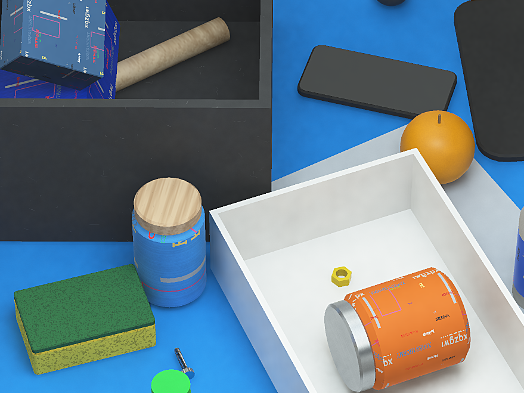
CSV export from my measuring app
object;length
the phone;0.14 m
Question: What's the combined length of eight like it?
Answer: 1.12 m.

